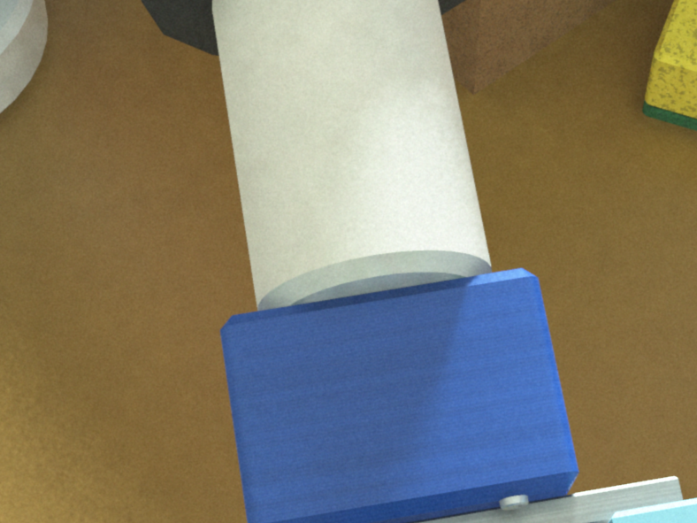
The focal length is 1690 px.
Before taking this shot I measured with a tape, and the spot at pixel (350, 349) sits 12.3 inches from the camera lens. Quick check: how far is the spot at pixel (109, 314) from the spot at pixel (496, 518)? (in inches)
about 13 inches
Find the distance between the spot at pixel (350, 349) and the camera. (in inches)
12.3 inches
